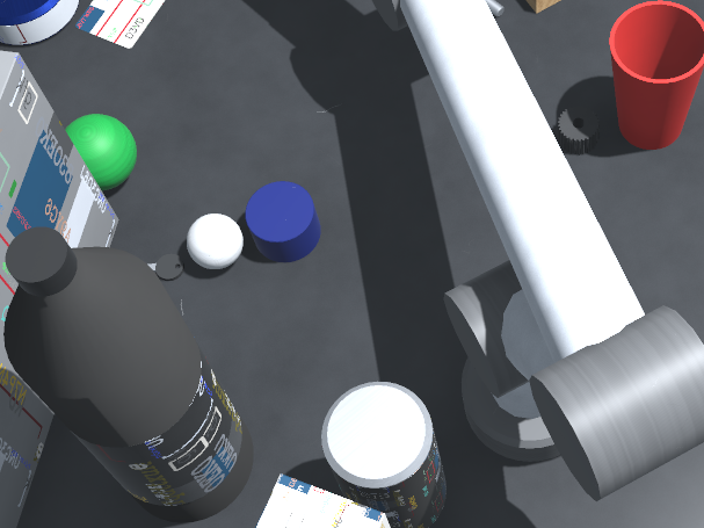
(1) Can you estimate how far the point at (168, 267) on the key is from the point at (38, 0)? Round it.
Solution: 10 in.
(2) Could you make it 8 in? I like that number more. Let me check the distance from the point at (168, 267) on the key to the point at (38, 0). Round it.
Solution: 10 in.
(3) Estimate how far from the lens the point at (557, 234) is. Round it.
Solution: 28 in.
